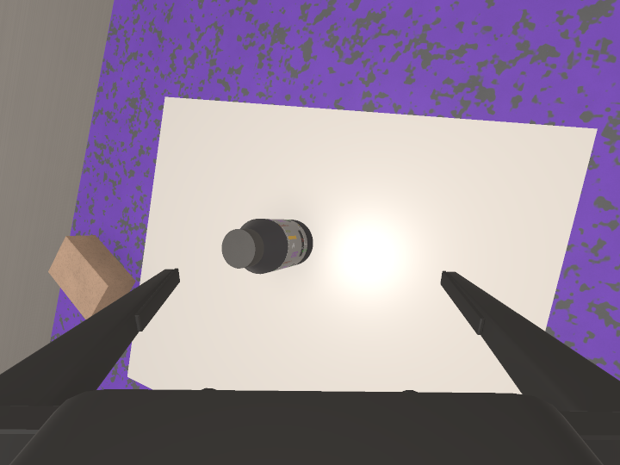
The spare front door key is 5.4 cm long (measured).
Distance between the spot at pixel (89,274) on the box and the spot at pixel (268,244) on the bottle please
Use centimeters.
26.9 cm
